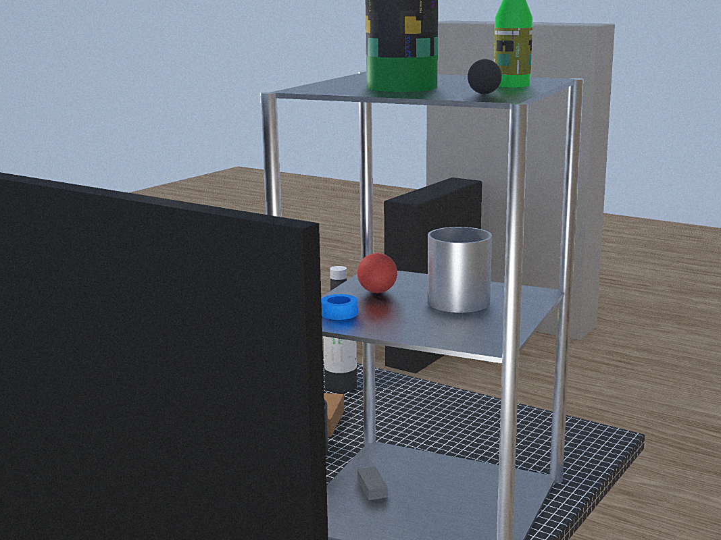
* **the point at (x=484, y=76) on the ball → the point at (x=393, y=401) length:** 0.79 metres
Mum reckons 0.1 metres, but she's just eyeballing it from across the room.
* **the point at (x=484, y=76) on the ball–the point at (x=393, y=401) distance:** 0.79 metres
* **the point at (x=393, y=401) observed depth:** 1.72 metres
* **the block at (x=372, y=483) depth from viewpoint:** 1.4 metres
